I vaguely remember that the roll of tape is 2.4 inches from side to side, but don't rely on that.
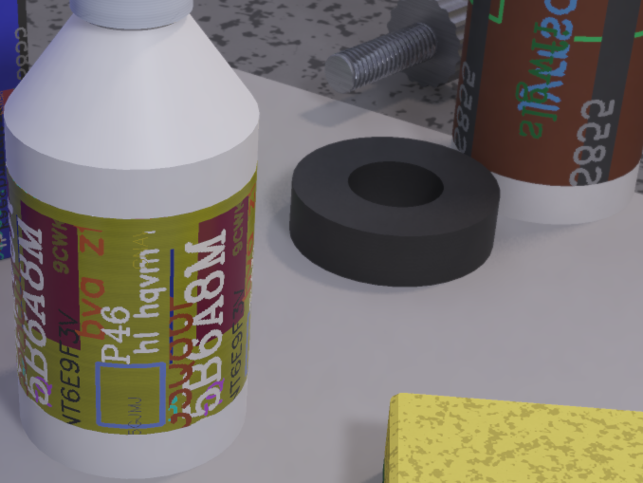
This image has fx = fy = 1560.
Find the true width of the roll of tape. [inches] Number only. 2.6
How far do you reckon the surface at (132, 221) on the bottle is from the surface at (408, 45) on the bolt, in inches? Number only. 10.4
